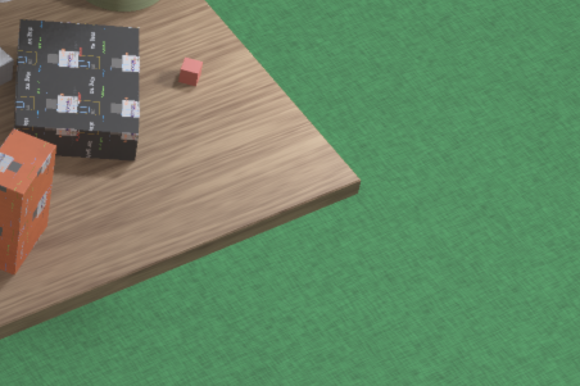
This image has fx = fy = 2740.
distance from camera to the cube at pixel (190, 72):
3.82 meters
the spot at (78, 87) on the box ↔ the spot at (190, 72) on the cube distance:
0.18 meters
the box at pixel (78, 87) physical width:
0.17 meters
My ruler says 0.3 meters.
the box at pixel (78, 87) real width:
0.3 meters
